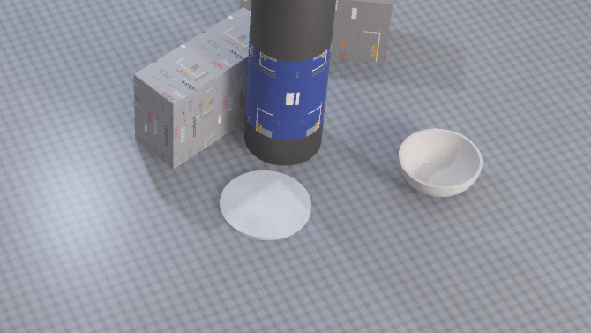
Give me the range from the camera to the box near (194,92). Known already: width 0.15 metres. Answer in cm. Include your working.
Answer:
Physical size ≈ 15.0 cm (given)
Endpoints: (135, 132), (247, 64)
Size in the image = √((247 − 135)² + (132 − 64)²) = 131 px
Focal length ≈ 1500 px
Distance from the camera = focal length × physical size / size in the image = 1500 × 15.0 / 131 = 171.8 cm
